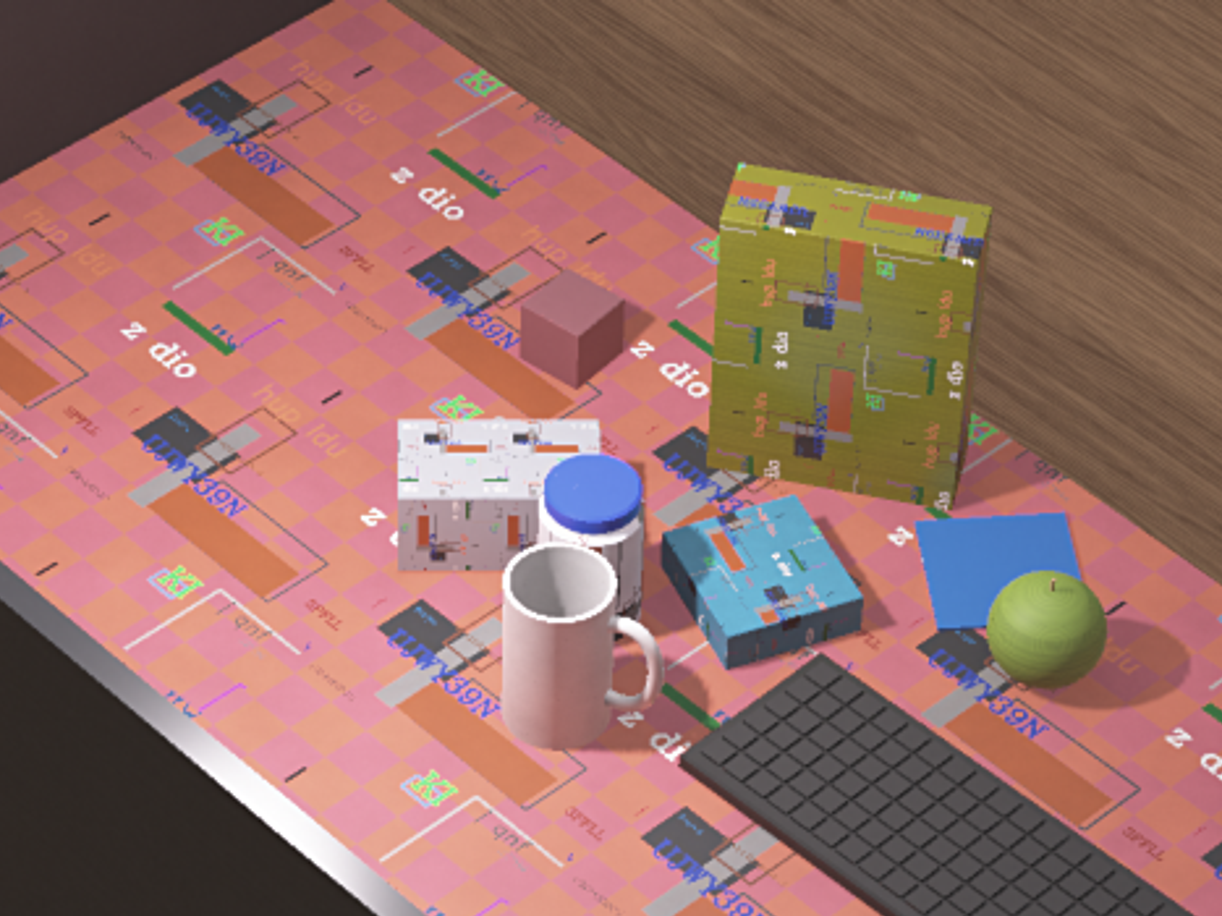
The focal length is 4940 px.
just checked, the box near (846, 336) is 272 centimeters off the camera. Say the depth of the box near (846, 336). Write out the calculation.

Distance ≈ 272.0 cm, as given
No estimate is needed, so the answer is 272.0 cm.
